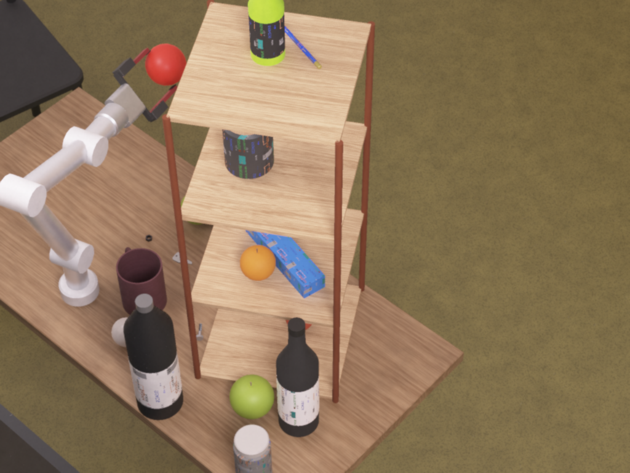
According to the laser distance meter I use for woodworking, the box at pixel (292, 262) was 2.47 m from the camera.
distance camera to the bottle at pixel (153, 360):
2.43 m
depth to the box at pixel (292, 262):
2.47 m
